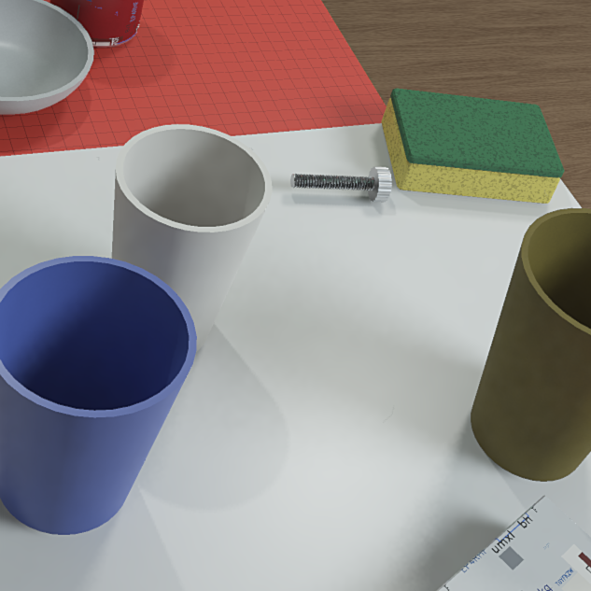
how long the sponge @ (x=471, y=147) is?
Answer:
about 3.9 inches
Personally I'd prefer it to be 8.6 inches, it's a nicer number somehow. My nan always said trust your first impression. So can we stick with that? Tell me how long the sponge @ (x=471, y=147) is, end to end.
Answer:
about 3.9 inches
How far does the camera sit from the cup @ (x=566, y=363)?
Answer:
about 21.2 inches
